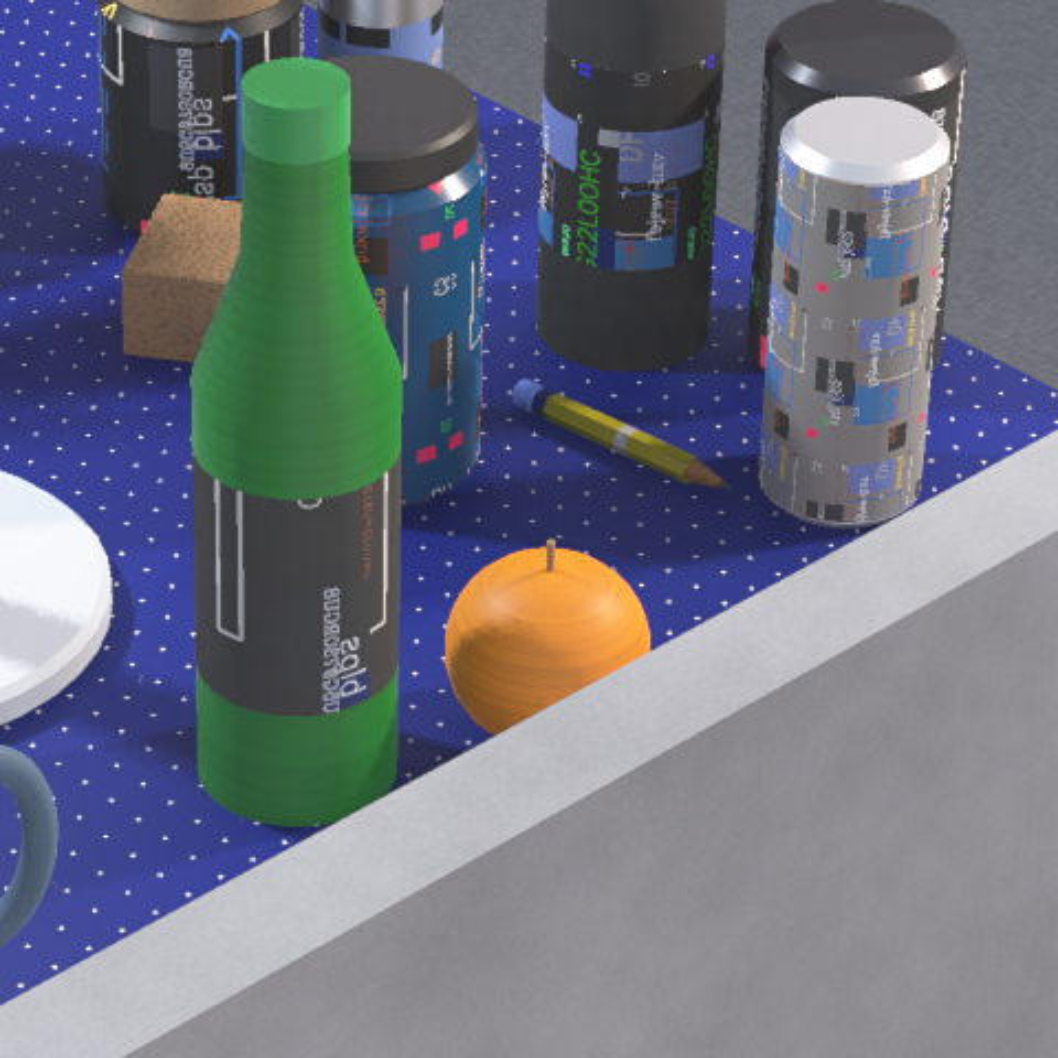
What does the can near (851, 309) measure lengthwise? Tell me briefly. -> 0.5ft, roughly.
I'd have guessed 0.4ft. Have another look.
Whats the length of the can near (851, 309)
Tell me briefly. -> close to 0.5ft
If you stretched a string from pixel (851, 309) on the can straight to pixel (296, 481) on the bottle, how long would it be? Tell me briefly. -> They're about 0.8ft apart.
